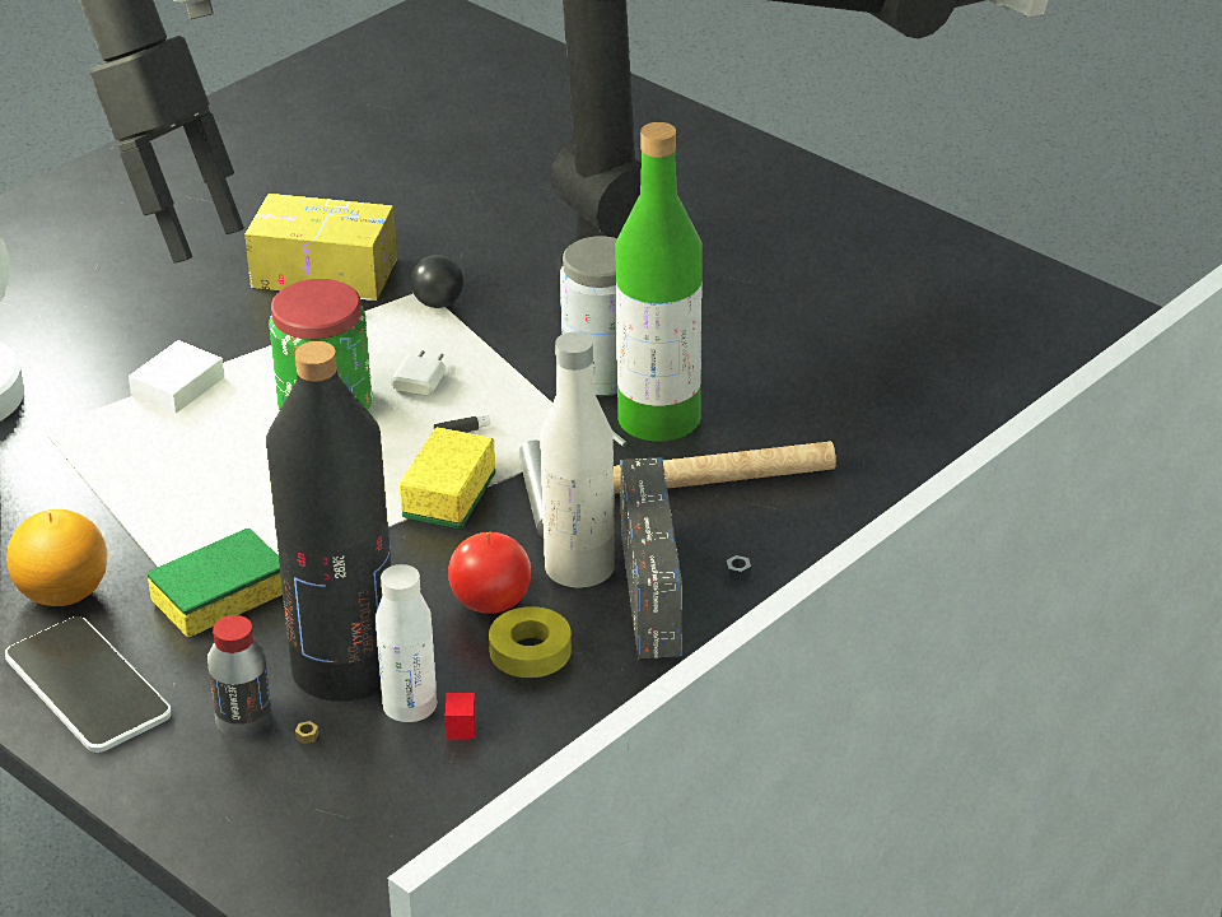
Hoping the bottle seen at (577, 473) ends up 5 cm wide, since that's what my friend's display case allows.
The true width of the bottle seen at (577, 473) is 6 cm.
